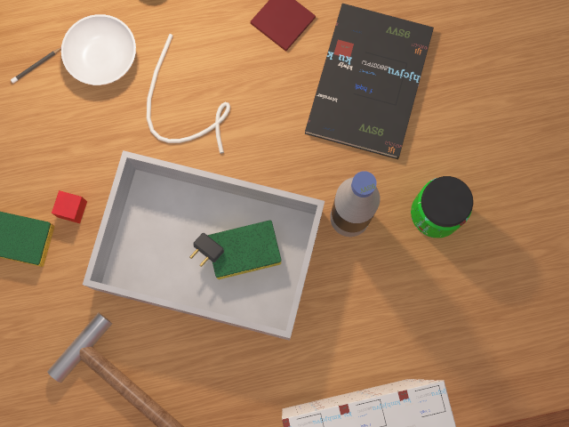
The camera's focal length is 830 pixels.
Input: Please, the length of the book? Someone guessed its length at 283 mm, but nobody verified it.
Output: My estimate is 219 mm.
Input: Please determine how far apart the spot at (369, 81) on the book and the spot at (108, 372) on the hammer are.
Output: Looks like 584 mm.
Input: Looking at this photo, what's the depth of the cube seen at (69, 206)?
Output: That's 1218 mm.
